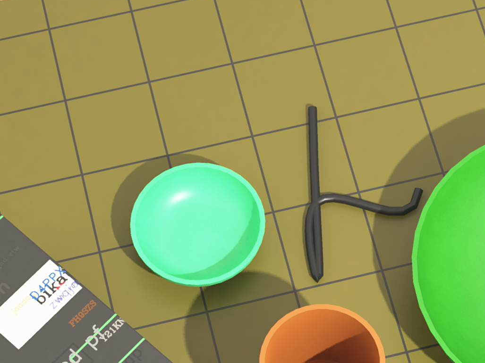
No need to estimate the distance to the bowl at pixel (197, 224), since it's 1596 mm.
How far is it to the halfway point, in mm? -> 798 mm
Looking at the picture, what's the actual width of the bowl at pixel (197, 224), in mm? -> Around 114 mm
